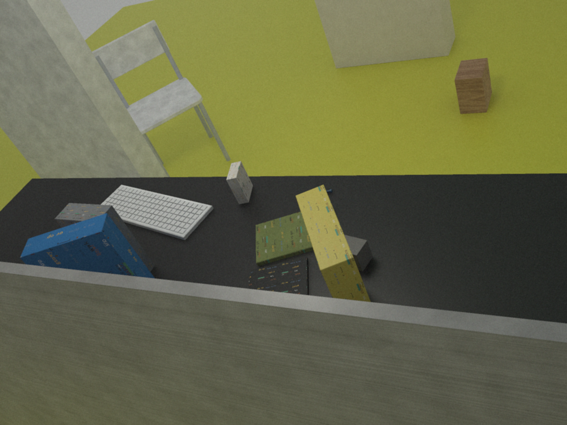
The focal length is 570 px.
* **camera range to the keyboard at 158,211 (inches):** 66
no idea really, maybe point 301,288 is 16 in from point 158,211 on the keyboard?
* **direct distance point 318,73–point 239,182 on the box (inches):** 104
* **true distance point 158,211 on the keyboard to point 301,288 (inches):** 24
